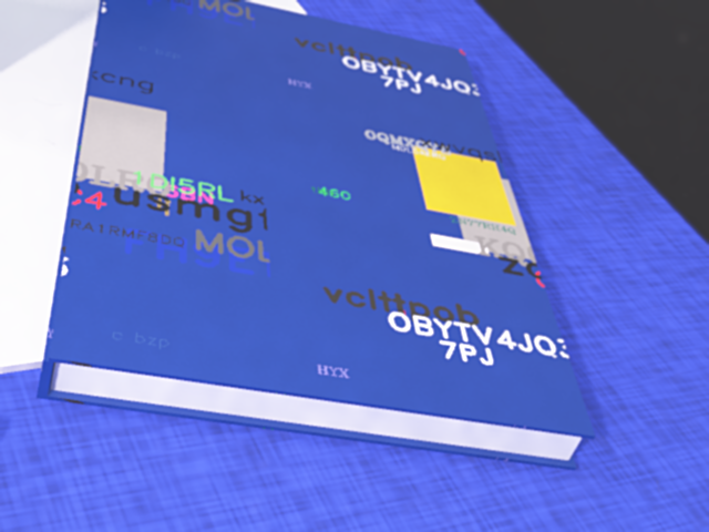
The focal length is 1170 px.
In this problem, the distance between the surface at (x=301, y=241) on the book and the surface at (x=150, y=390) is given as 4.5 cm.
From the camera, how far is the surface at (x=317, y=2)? approximately 31.1 cm
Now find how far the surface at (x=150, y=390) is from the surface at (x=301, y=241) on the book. 4.5 cm
